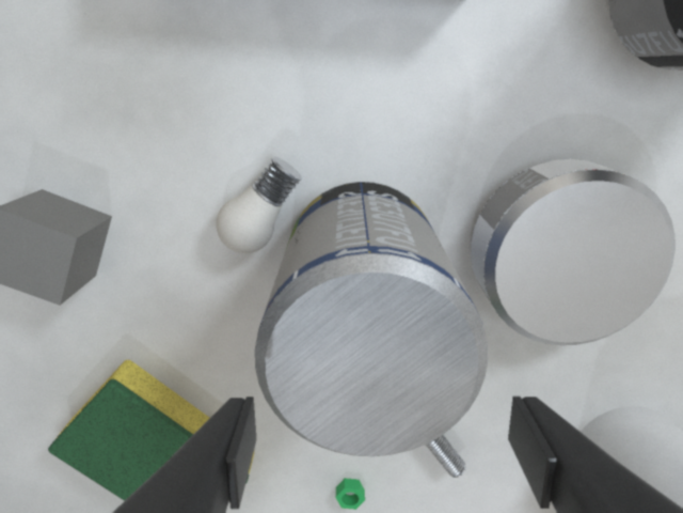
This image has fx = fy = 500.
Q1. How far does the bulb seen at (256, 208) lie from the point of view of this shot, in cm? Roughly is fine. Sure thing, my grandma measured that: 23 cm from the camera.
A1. 23 cm.

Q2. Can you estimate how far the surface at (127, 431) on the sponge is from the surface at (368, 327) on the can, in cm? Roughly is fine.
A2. ~19 cm.

